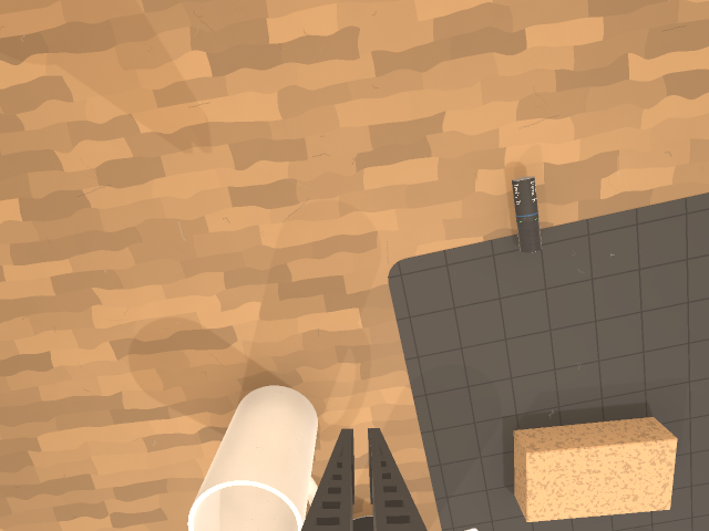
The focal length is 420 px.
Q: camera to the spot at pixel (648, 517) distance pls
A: 362 mm
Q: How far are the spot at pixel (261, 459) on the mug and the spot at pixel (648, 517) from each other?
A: 343 mm
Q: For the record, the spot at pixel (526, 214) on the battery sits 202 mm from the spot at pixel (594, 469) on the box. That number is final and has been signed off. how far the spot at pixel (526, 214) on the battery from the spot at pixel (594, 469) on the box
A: 202 mm
